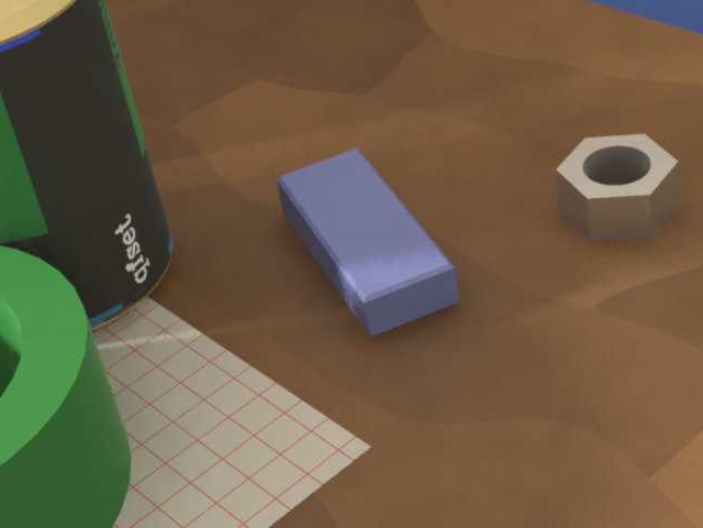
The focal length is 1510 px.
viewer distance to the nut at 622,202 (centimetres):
45.7
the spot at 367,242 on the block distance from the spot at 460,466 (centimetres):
8.6
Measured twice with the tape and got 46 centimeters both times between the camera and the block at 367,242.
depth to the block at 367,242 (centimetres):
46
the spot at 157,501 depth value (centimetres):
41
